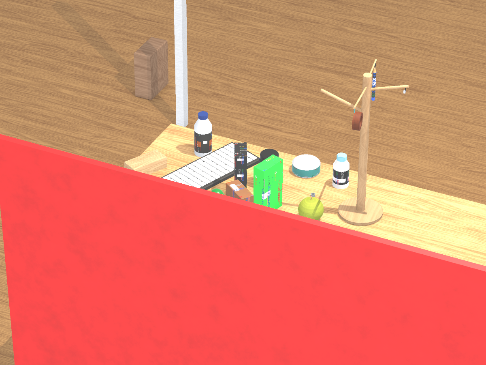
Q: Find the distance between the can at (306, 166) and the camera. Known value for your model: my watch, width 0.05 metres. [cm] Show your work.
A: Real size ≈ 8.3 cm
Endpoints: (292, 166), (320, 166)
Size in pixels = 320 - 292 = 28 px
Focal length ≈ 1700 px
Distance from the camera = focal length · real size / size in pixels = 1700 · 8.3 / 28 = 503.9 cm
